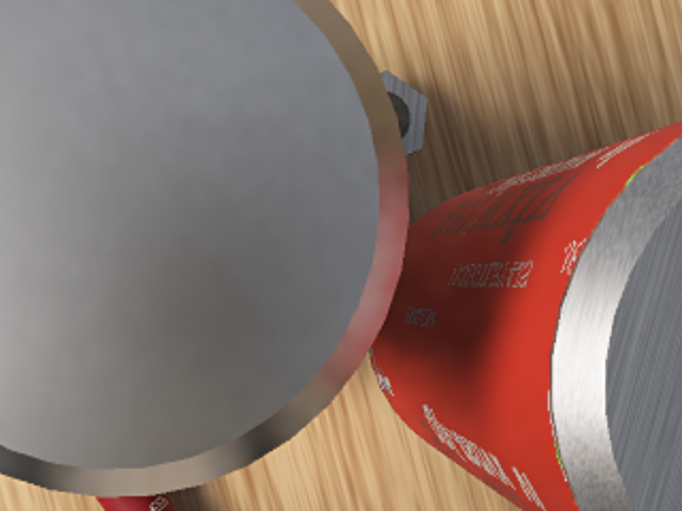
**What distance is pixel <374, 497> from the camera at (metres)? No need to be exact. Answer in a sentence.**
It's 0.22 meters away.

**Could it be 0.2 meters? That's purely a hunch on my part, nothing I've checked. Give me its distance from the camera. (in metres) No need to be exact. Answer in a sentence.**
It's 0.22 meters away.

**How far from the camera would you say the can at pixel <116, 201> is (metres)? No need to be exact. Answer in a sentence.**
The depth is 0.1 meters.

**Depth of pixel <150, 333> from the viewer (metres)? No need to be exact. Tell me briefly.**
Around 0.1 meters.

